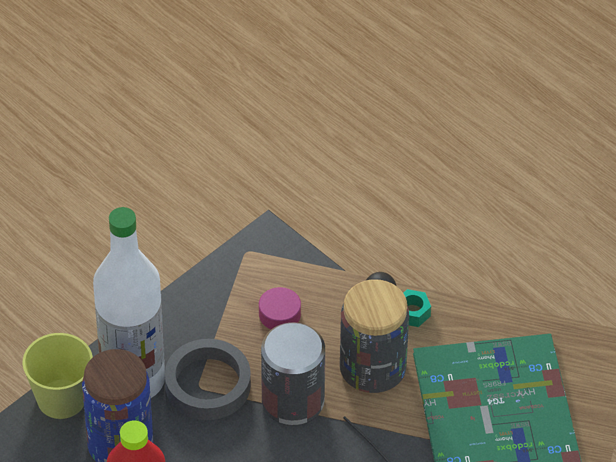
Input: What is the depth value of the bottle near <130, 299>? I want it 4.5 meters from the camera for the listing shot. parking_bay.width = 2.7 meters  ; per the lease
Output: 3.33 meters
